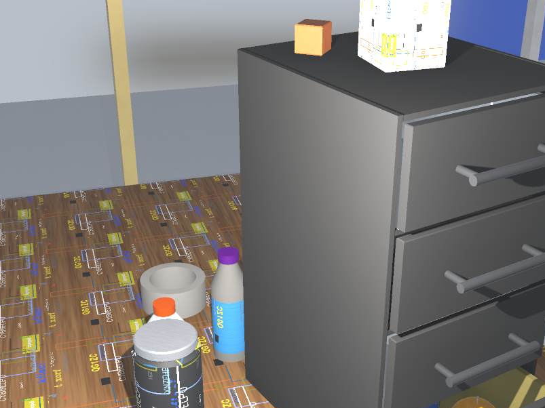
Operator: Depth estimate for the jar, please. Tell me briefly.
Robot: 100.6 cm, roughly.
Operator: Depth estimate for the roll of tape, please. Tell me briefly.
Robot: Approximately 138.3 cm.
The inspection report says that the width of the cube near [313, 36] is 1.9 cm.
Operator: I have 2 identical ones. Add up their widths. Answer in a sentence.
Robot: That would be 3.8 cm.
